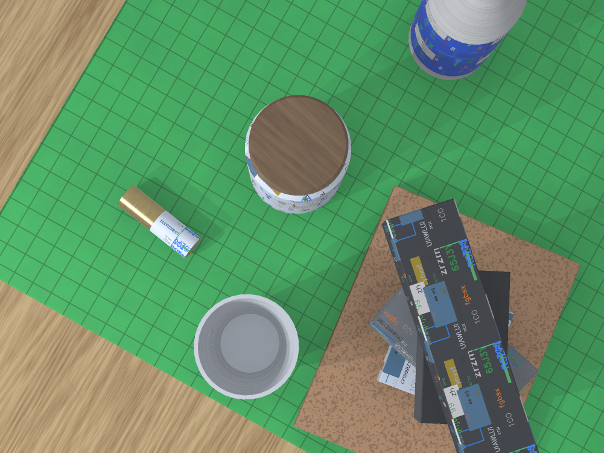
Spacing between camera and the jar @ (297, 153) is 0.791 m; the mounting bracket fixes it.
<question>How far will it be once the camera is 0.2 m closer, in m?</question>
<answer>0.591 m</answer>
